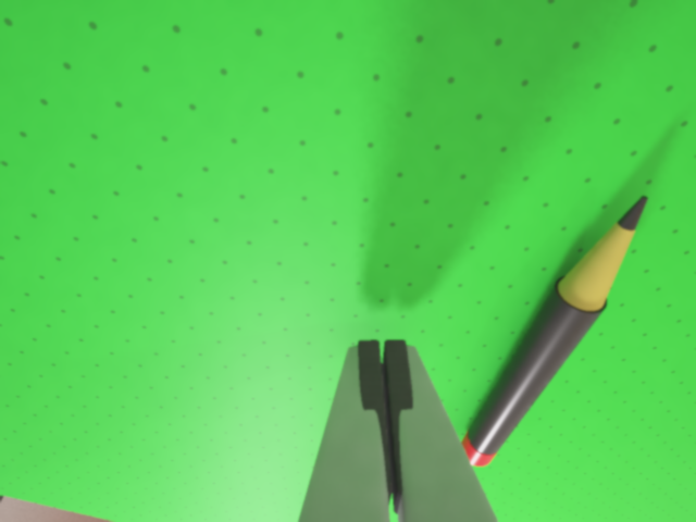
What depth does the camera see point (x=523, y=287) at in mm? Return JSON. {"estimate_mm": 113}
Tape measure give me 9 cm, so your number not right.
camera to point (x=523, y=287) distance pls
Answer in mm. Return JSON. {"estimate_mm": 90}
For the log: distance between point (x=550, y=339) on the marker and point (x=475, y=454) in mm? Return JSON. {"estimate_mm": 53}
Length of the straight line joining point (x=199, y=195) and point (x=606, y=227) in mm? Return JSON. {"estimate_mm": 70}
